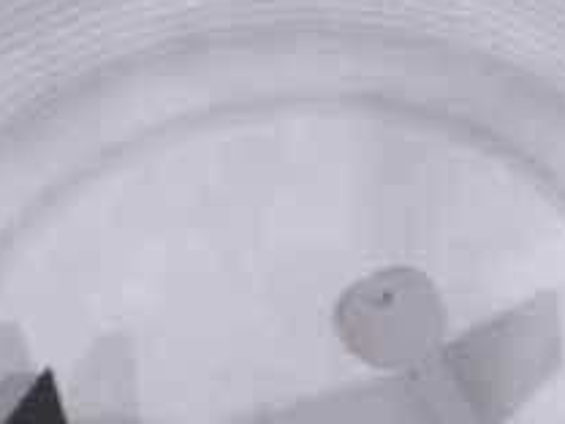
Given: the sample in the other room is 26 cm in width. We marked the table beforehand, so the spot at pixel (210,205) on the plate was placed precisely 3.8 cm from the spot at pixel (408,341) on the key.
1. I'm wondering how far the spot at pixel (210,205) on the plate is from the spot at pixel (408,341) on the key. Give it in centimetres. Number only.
3.8
